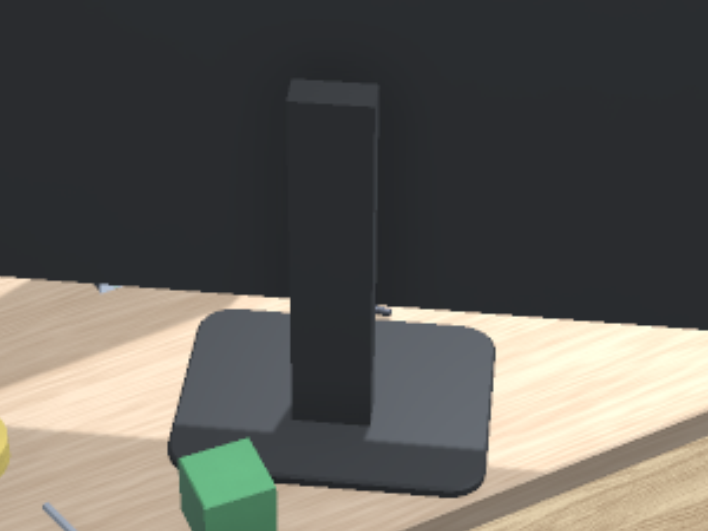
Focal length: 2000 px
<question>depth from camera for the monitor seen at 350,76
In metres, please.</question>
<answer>1.25 m</answer>
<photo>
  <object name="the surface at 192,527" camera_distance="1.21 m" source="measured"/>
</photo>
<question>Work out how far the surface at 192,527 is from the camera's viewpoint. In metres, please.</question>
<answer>1.21 m</answer>
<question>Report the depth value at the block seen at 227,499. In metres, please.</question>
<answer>1.17 m</answer>
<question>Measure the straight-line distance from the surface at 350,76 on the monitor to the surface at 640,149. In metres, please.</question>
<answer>0.17 m</answer>
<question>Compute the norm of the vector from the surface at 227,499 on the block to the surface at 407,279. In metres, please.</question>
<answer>0.17 m</answer>
